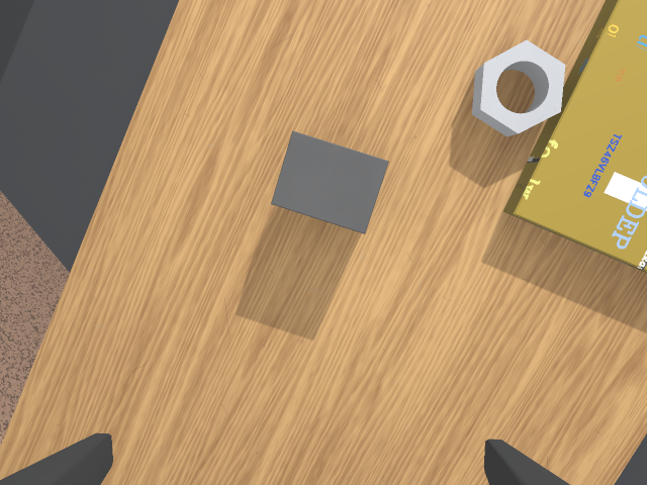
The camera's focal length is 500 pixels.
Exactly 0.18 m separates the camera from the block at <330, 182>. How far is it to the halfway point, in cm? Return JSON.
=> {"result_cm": 9}
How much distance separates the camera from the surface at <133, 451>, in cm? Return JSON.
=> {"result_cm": 24.3}
